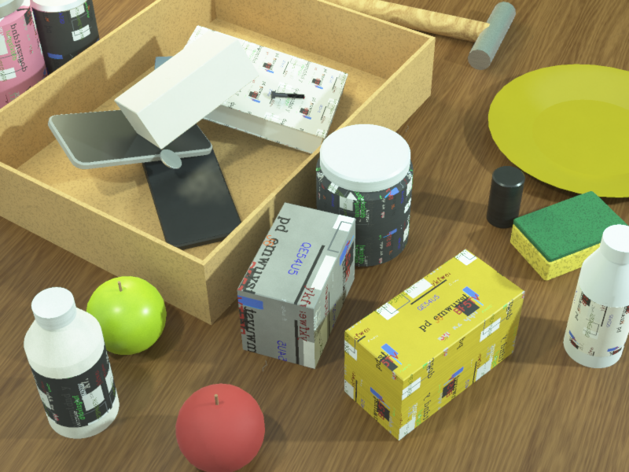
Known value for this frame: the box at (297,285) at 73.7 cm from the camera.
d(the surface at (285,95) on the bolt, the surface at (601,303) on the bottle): 37.6 cm
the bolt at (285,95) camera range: 95.1 cm
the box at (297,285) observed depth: 73.7 cm
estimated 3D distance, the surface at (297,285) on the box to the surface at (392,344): 8.8 cm
